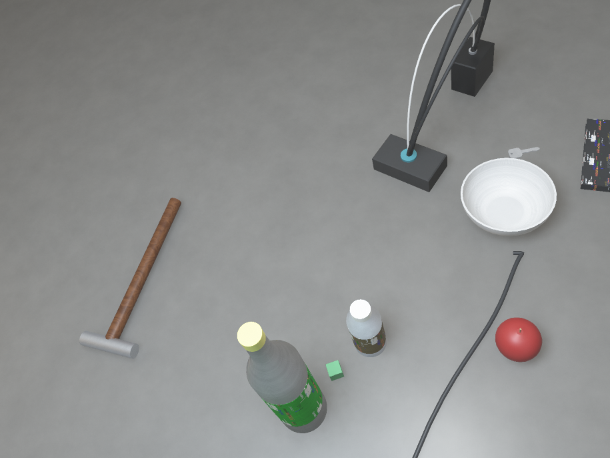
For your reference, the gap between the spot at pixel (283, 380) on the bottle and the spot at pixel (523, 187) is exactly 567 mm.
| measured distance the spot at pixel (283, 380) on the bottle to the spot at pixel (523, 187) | 567 mm. |
